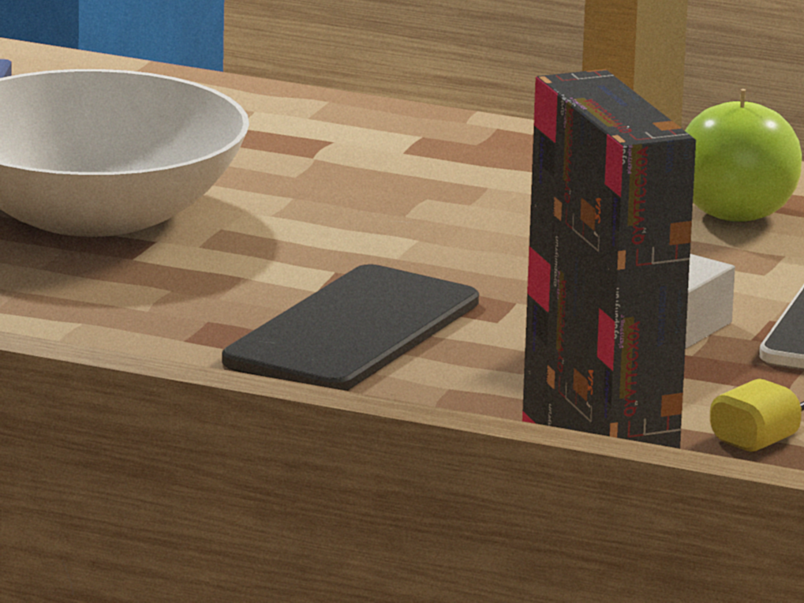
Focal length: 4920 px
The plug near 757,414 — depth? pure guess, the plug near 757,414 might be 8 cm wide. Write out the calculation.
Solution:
Physical size: about 4.4 cm
Edges: (714, 432), (796, 397)
Apparent size = sqrt((796 - 714)^2 + (432 - 397)^2) = 89 px
Distance = focal length * physical size / apparent size = 4920 * 4.4 / 89 = 243.2 cm
